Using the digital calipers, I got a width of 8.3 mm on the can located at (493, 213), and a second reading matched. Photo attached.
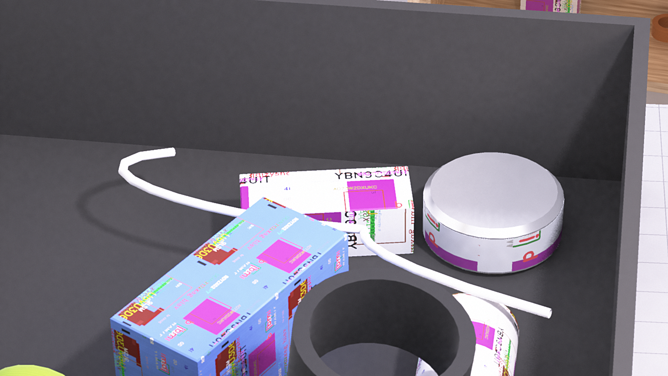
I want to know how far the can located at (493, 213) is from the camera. 125 cm
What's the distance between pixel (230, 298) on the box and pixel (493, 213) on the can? 19.5 cm
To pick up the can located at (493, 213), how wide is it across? Roughly 8.3 cm. The 8.3 mm figure must have the wrong number or unit.
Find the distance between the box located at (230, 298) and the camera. 113.6 cm
